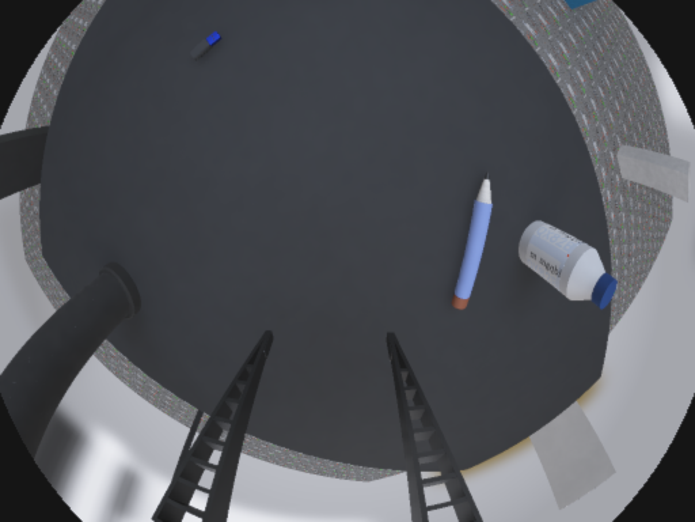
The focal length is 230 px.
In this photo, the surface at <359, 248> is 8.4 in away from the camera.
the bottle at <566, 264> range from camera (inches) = 5.6
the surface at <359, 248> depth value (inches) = 8.4
